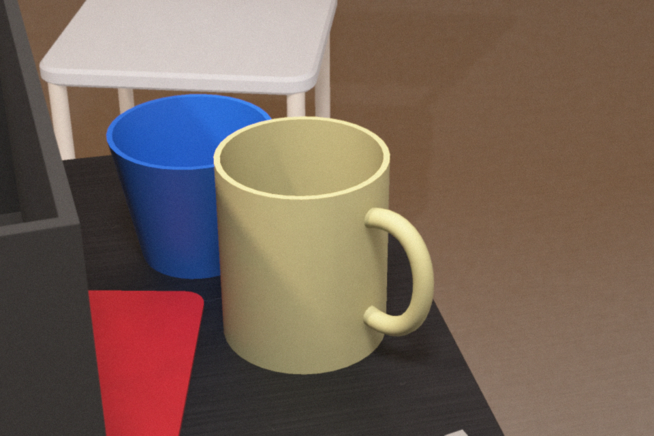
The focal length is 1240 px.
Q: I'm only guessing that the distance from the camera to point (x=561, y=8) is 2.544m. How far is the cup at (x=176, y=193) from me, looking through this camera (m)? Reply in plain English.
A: The cup at (x=176, y=193) has a depth from the camera of 0.657m.
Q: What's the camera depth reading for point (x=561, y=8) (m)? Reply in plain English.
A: The camera is separated from point (x=561, y=8) by 3.389m.
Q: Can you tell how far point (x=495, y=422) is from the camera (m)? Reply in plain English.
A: The z-distance from the camera to point (x=495, y=422) is 0.591m.
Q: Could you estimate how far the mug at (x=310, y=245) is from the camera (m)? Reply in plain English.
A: The z-distance from the camera to the mug at (x=310, y=245) is 0.585m.
